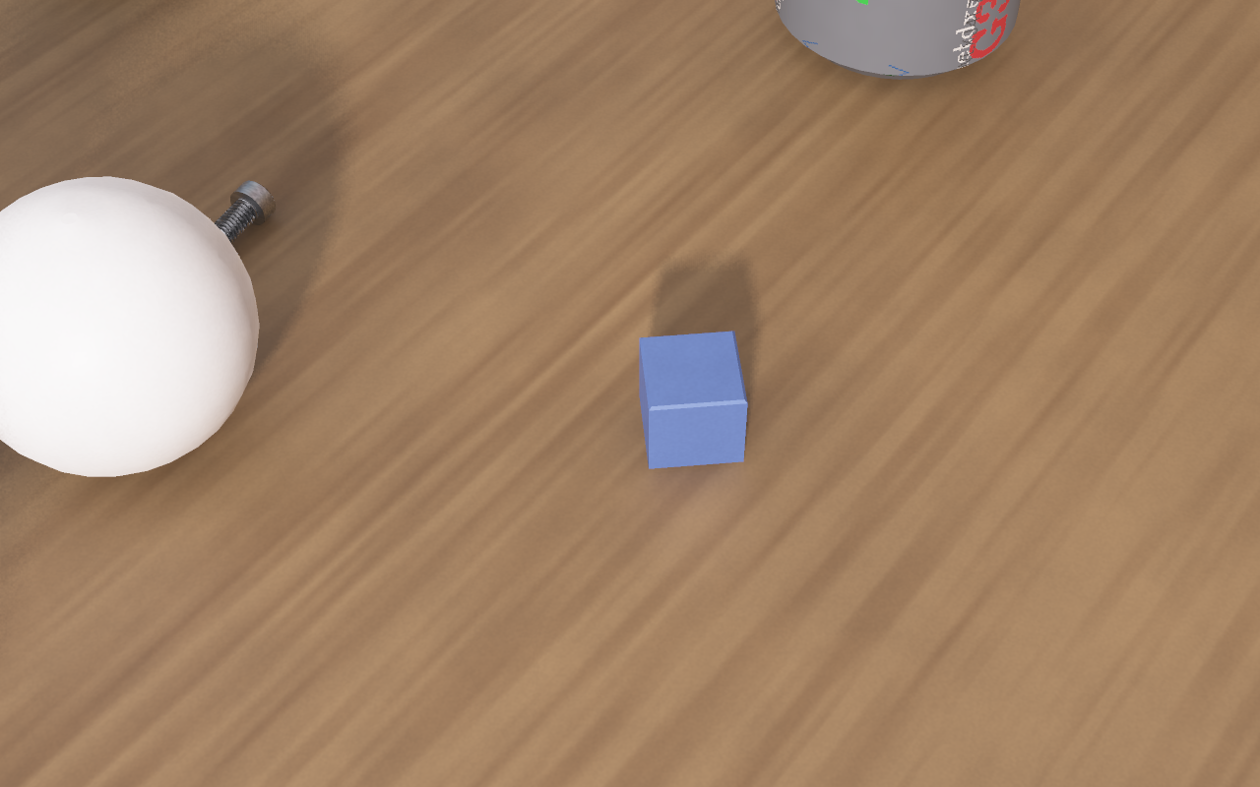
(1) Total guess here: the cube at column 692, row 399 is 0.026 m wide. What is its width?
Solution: ~0.02 m.
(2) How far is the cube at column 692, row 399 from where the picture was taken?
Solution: ~0.334 m.
